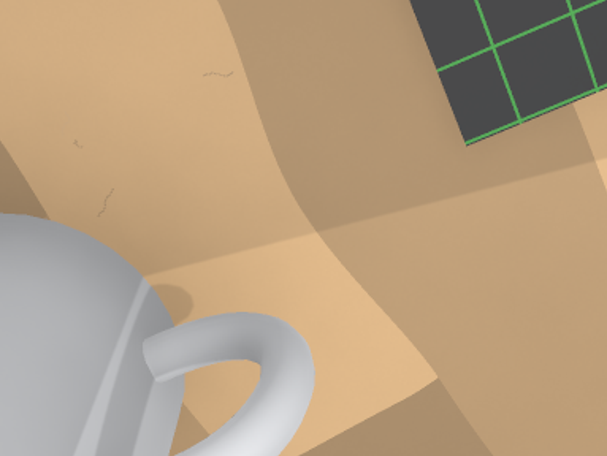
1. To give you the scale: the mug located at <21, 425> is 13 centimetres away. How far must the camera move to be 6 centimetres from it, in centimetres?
It works out to 7 centimetres.
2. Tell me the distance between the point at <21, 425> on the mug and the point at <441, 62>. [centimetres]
It comes to 9 centimetres.
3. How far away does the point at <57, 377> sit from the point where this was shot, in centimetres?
That's 14 centimetres.
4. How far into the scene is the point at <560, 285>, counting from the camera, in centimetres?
The camera is 19 centimetres from the point at <560, 285>.
